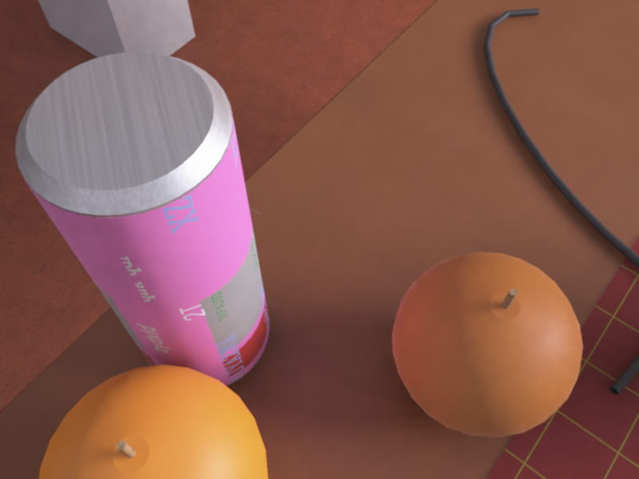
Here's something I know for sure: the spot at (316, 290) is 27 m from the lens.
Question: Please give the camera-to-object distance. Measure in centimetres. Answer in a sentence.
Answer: 27 m can't be right. It looks like about 27.3 centimetres.

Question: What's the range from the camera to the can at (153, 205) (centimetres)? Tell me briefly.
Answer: Somewhere near 13.8 centimetres.

